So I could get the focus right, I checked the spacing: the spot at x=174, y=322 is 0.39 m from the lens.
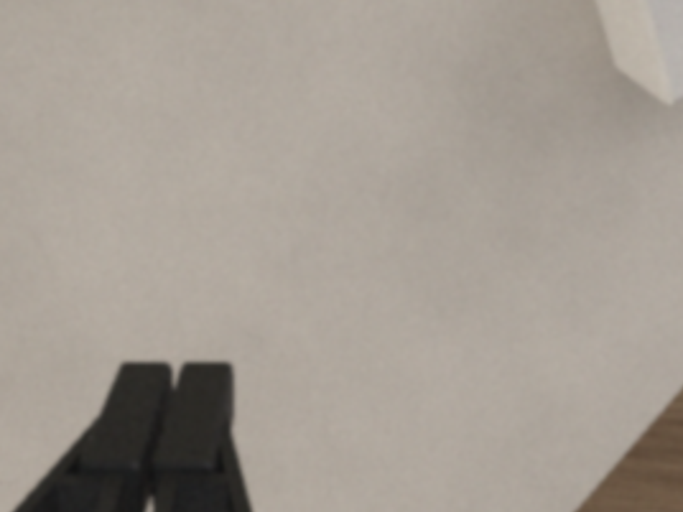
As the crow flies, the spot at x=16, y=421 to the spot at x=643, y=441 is 0.24 m.
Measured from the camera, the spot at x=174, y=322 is 0.39 m away.
